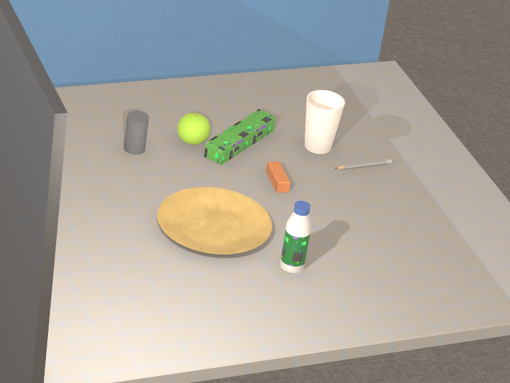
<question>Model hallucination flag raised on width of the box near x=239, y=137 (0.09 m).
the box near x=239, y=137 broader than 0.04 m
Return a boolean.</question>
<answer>True</answer>
